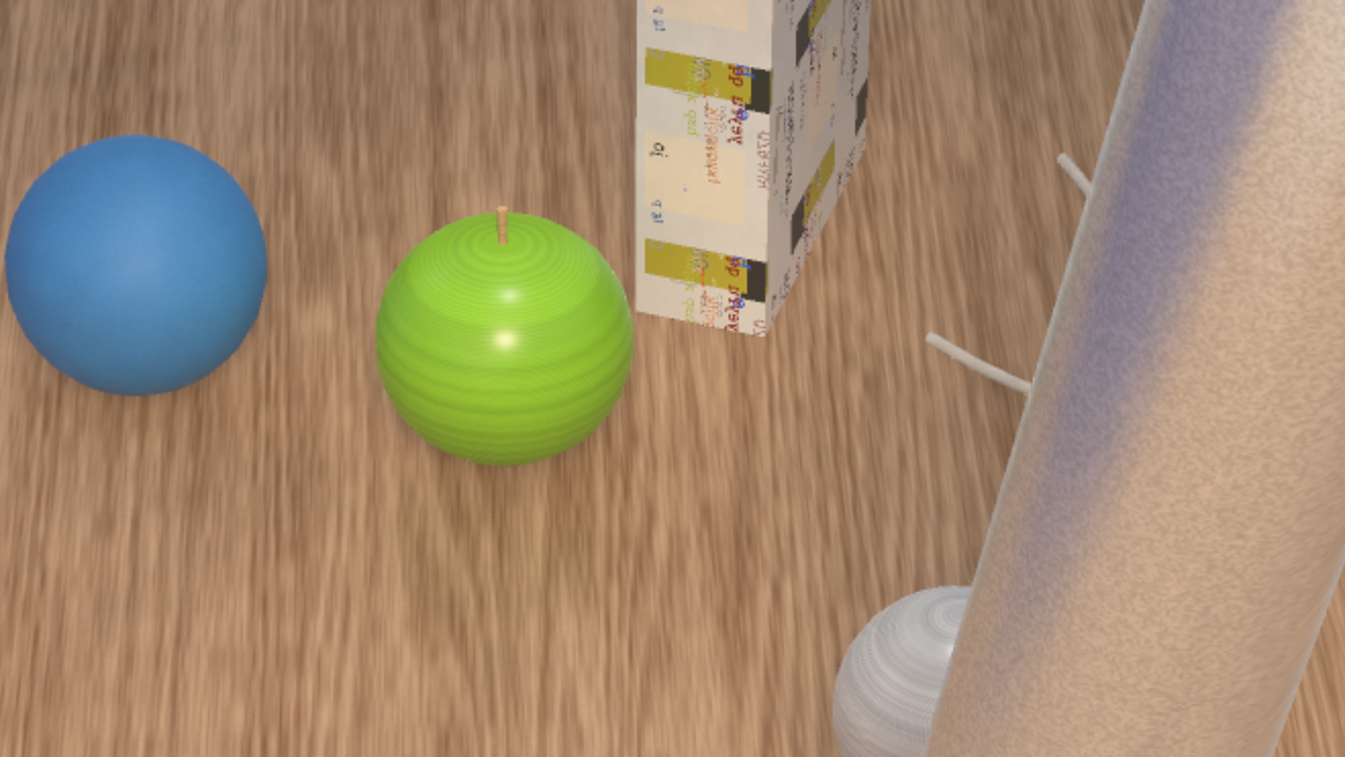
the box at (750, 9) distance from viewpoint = 1.24m
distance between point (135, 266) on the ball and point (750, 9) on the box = 0.17m
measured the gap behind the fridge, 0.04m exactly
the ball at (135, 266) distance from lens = 1.23m
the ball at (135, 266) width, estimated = 0.06m
